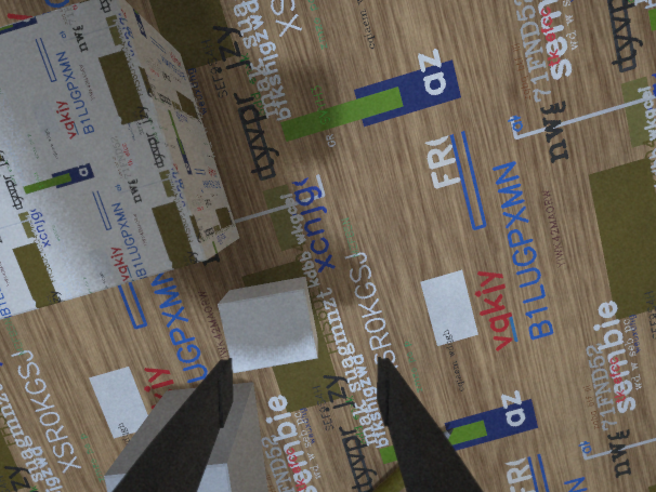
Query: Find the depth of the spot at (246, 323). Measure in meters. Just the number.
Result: 0.209
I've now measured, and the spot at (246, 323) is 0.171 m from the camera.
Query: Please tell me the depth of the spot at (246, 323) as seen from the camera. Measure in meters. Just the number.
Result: 0.171
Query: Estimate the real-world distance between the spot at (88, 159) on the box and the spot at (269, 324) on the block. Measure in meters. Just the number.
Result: 0.095
